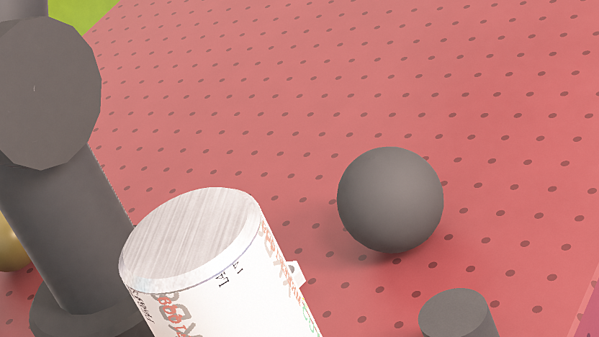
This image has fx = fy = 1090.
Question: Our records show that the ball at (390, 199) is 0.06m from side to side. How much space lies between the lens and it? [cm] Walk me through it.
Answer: Real size ~ 6.0 cm (as stated)
Endpoints: (345, 169), (435, 229)
Size in pixels = sqrt((435 - 345)**2 + (229 - 169)**2) = 108 px
Distance = focal length * real size / size in pixels = 1090 * 6.0 / 108 = 60.6 cm
